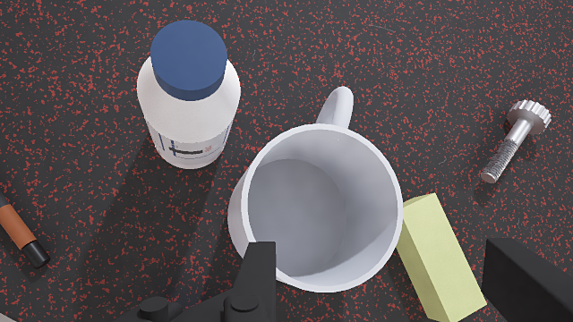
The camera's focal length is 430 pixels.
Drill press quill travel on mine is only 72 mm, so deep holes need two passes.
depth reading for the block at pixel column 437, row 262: 278 mm
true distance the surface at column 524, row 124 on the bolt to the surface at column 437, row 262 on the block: 132 mm
